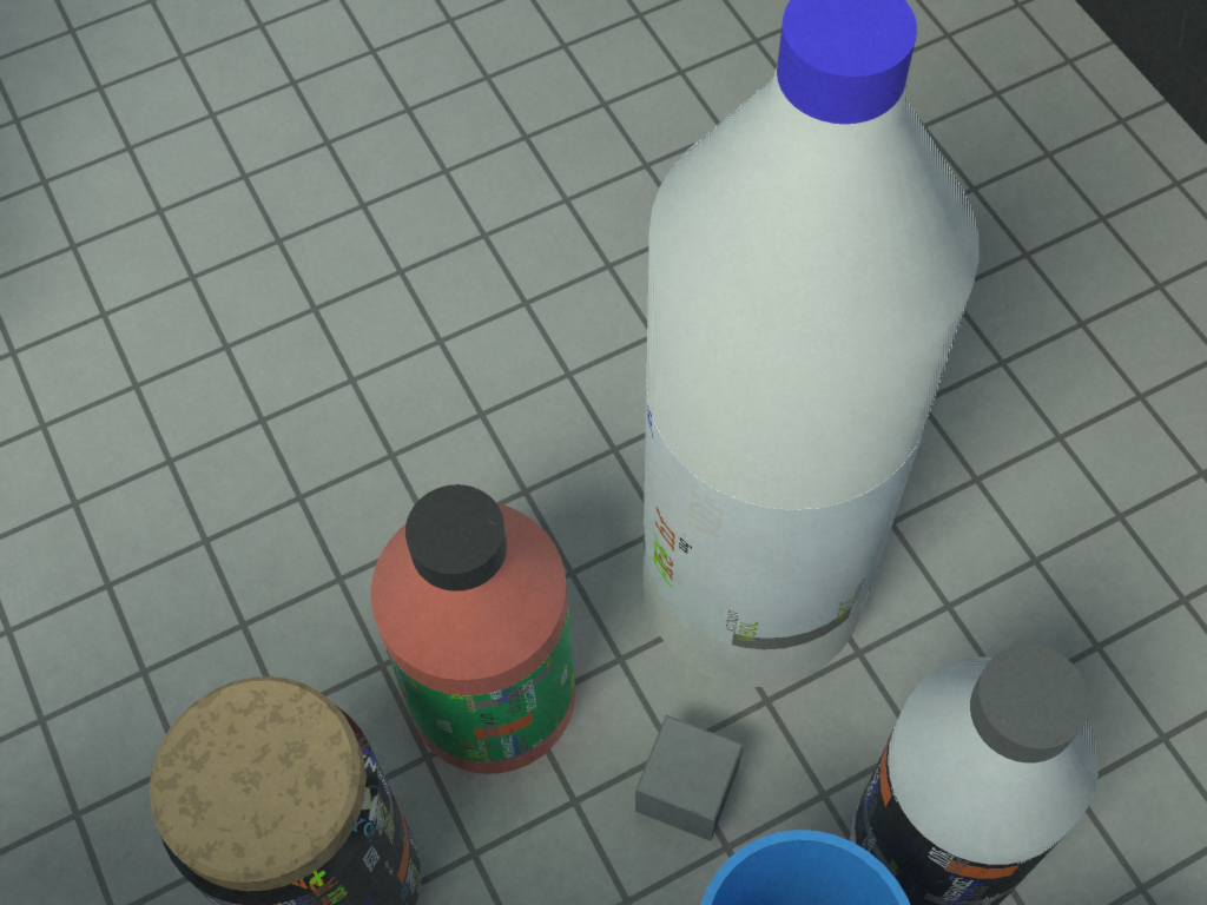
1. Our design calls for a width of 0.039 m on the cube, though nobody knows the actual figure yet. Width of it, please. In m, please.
~0.031 m
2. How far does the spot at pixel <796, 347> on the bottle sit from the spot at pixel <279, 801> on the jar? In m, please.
~0.196 m
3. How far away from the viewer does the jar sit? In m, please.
~0.447 m
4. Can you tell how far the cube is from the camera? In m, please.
~0.557 m
